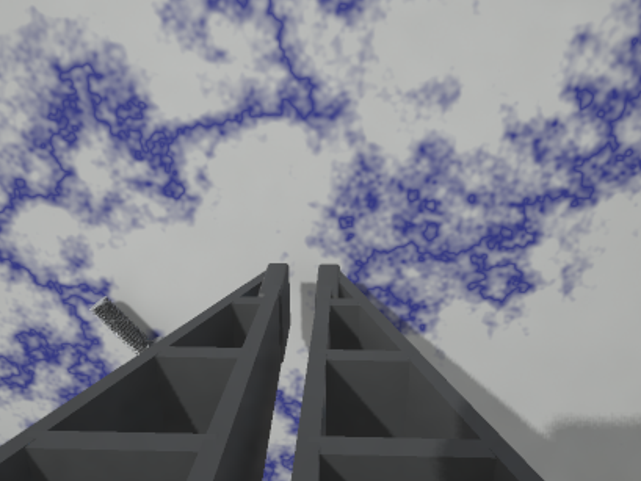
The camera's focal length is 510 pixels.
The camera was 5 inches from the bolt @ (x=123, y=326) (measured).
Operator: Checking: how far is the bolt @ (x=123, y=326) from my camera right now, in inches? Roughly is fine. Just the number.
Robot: 5
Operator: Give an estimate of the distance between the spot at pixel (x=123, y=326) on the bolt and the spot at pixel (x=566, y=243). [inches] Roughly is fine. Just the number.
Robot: 4
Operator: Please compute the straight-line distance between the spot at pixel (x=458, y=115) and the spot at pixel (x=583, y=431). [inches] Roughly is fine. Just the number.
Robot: 4
